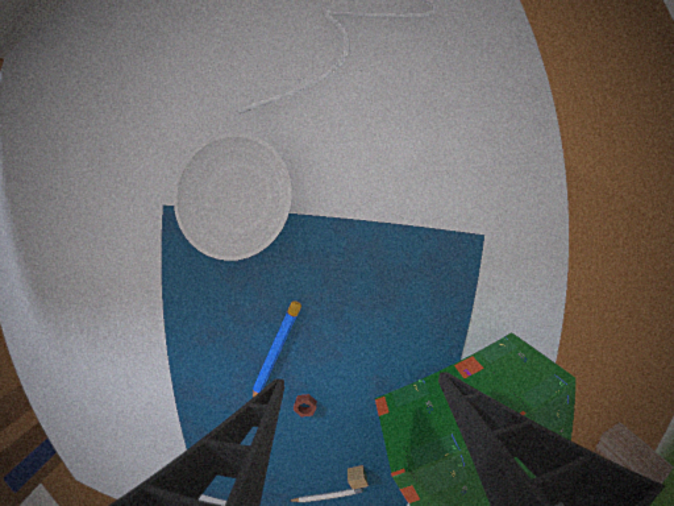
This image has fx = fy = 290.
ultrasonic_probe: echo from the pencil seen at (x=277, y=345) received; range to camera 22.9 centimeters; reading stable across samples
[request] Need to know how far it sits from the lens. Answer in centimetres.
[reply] It's 22.9 centimeters away.
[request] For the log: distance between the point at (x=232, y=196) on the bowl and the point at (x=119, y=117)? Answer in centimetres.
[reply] Straight line: 16.5 centimeters.
